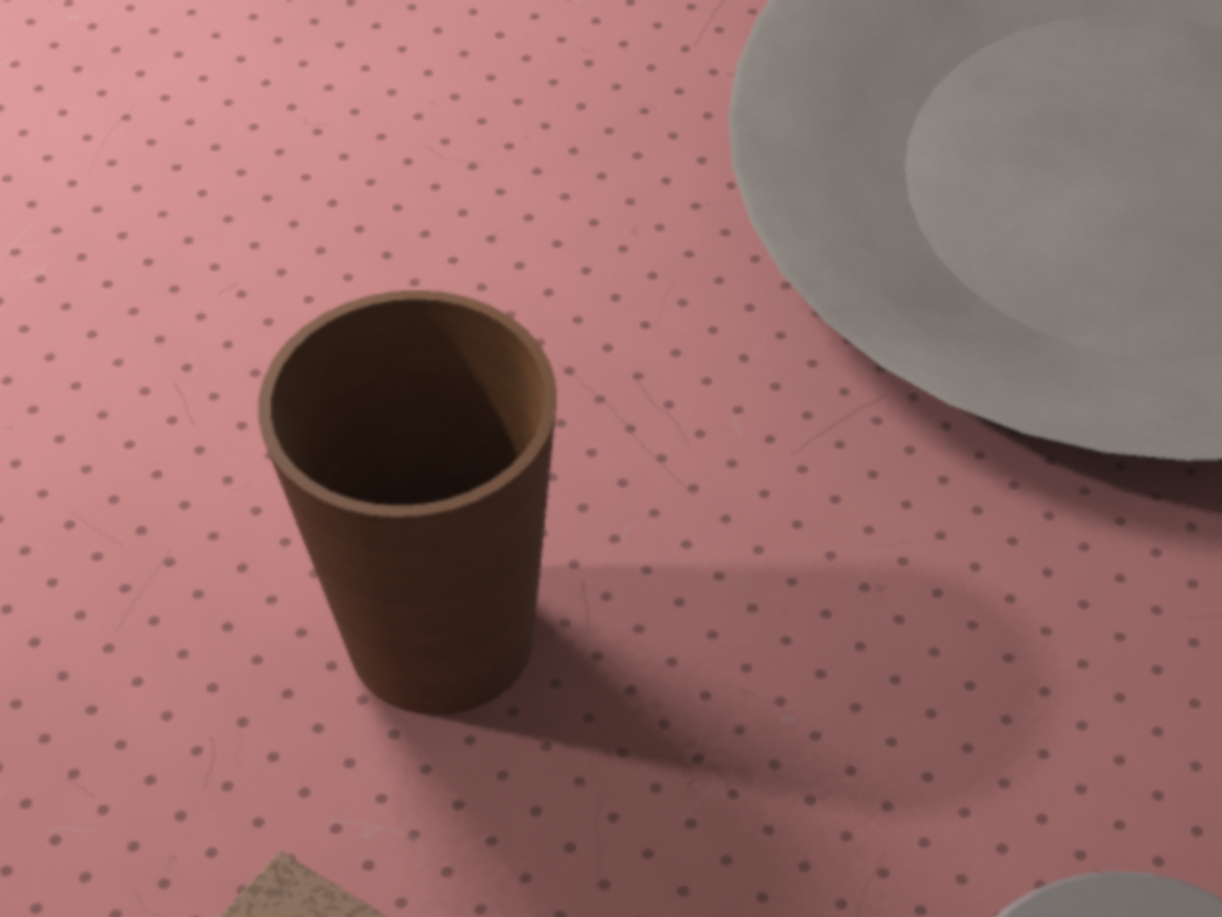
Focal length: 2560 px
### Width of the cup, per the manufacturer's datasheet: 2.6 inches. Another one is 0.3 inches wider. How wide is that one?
2.9 inches

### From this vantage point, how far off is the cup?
about 26.1 inches

